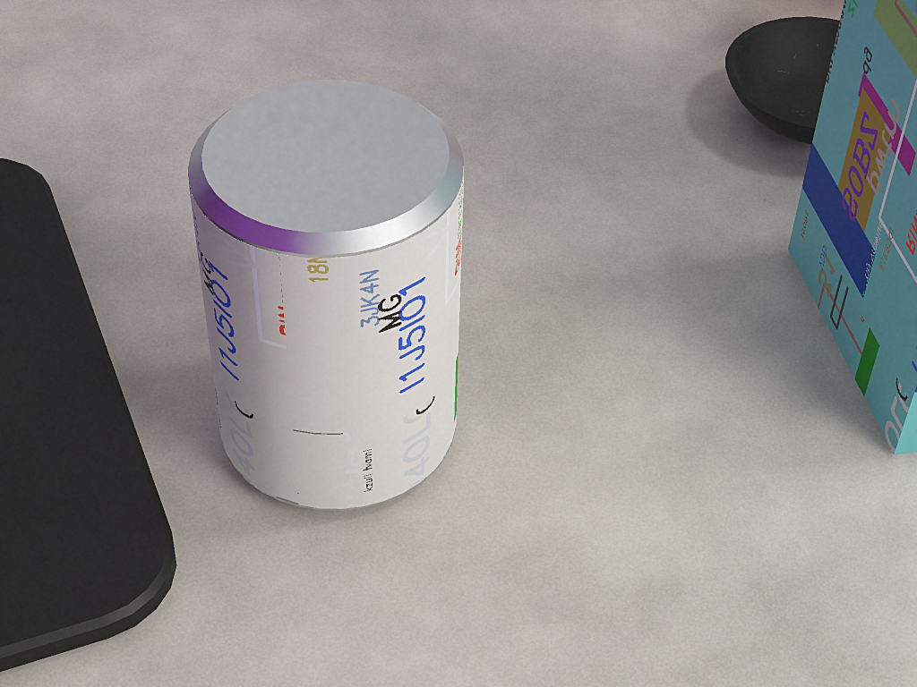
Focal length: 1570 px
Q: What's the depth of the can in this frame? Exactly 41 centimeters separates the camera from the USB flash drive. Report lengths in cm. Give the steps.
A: True size ≈ 7.1 cm
Edge pixels: (203, 295), (459, 295)
Apparent size = 459 - 203 = 256 px
Depth = focal length · true size / apparent size = 1570 · 7.1 / 256 = 43.5 cm
